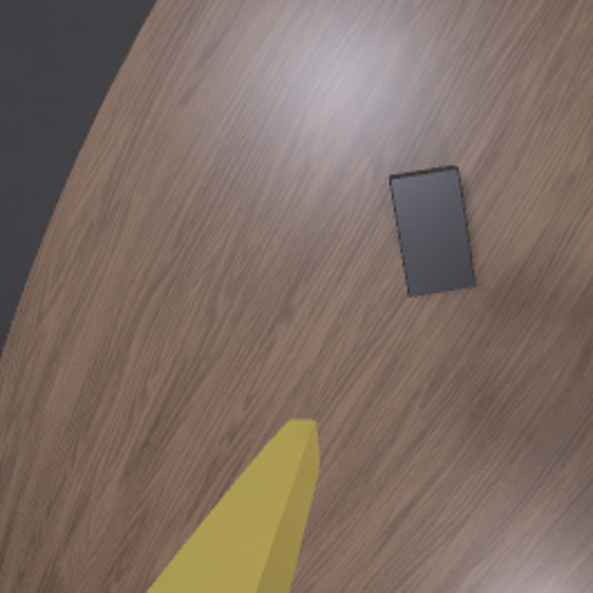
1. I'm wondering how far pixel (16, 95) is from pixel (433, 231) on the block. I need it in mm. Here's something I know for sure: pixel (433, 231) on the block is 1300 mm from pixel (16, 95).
1300 mm.
